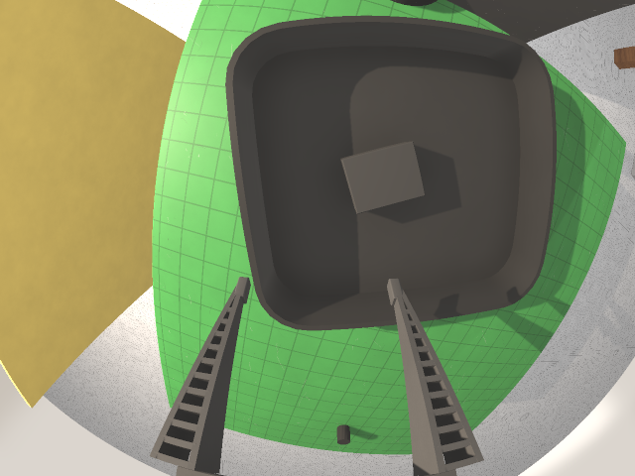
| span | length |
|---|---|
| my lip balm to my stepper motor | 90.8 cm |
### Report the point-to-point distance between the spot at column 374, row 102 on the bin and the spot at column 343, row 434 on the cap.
~45.7 cm

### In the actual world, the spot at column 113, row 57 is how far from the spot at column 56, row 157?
~21.1 cm

